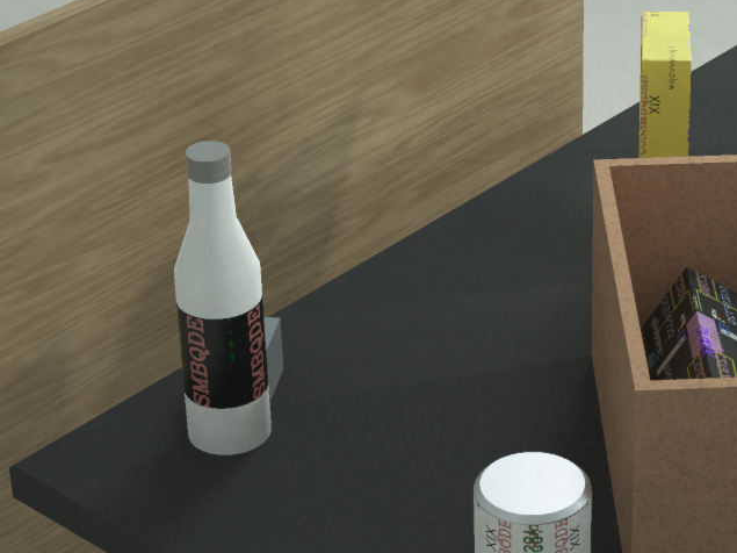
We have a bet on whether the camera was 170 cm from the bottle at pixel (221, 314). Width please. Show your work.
Depth: about 167.5 cm
Endpoints: (177, 300), (261, 294)
Size in pixels = sqrt((261 - 177)^2 + (300 - 294)^2) = 84 px
Focal length: about 2400 px
Physical size = depth * size in pixels / focal length = 167.5 * 84 / 2400 = 5.9 cm
